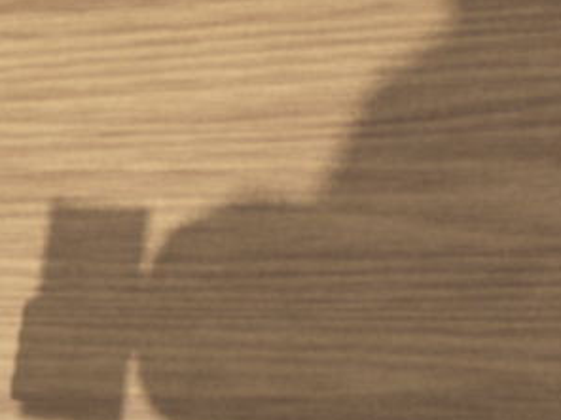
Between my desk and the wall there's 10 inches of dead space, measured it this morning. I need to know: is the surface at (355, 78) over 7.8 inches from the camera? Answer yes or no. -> no
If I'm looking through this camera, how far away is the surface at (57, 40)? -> approximately 6.5 inches
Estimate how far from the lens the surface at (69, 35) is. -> approximately 6.5 inches
